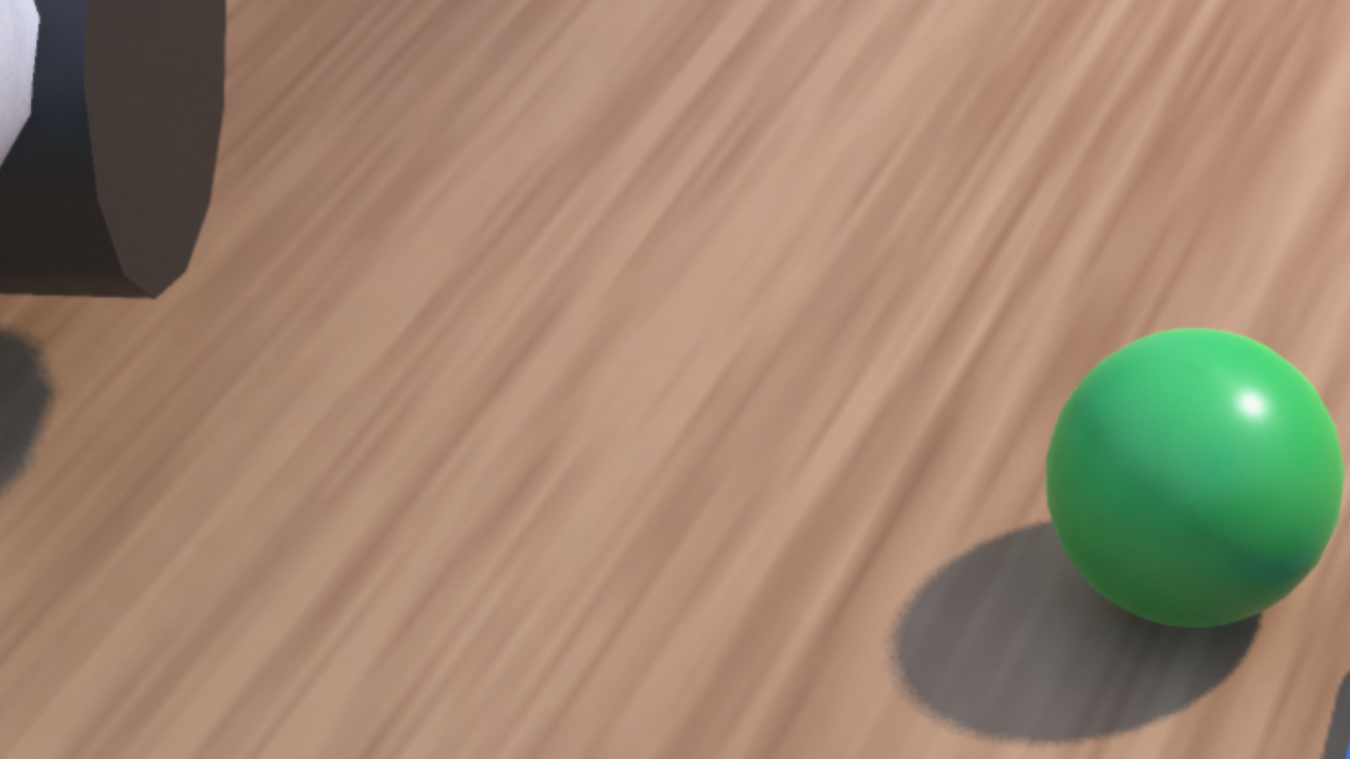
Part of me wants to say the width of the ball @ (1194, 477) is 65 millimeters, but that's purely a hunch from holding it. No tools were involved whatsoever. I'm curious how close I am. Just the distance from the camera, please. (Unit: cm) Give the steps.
Actual span ≈ 4.2 cm
Edges: (1046, 478), (1343, 478)
Span in the image = 1343 − 1046 = 297 px
Focal length ≈ 3110 px
Depth = focal length × actual span ÷ span in the image = 3110 × 4.2 ÷ 297 = 44.0 cm
